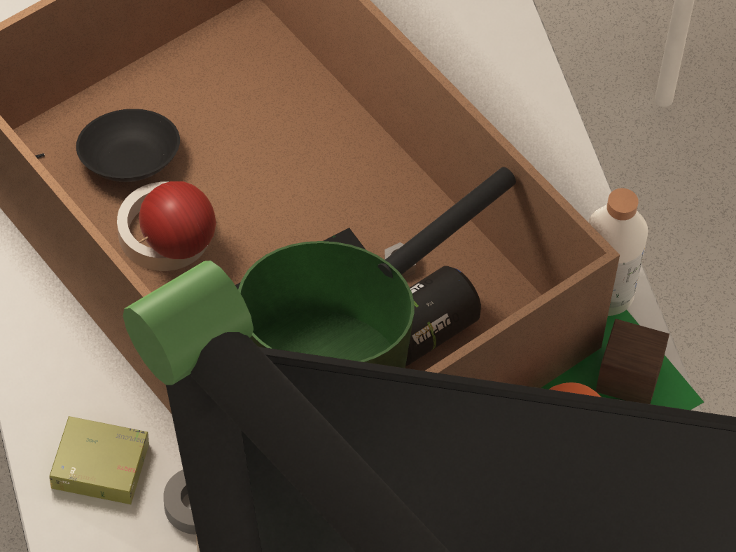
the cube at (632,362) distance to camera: 2.49 meters
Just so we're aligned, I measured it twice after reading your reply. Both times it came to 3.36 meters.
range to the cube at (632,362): 3.36 meters
